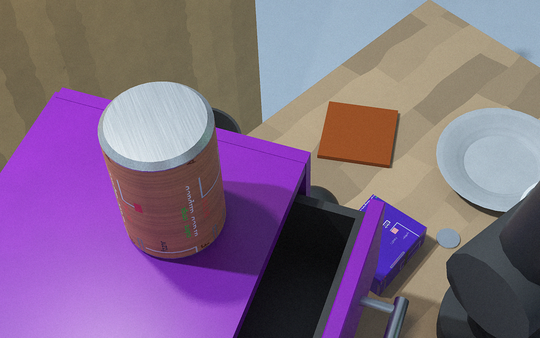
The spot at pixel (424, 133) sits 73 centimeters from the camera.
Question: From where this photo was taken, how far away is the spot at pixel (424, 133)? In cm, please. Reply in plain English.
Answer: The stated value is 73 centimeters.

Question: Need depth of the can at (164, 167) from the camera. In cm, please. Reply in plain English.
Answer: 39.4 centimeters.

